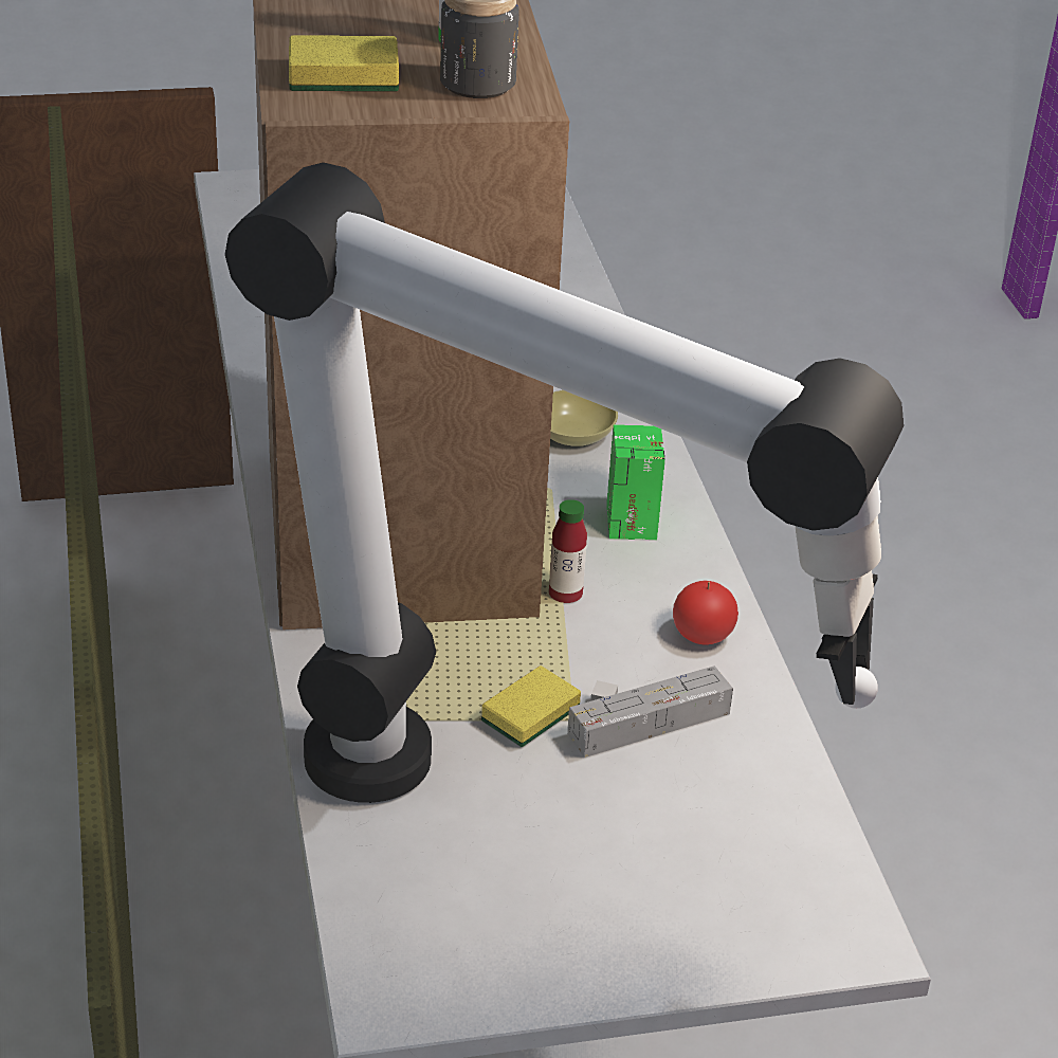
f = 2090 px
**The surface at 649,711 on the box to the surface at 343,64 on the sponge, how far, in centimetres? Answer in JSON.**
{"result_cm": 78}

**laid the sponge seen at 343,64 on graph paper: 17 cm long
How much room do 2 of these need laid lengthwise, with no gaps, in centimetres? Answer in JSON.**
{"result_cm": 34}

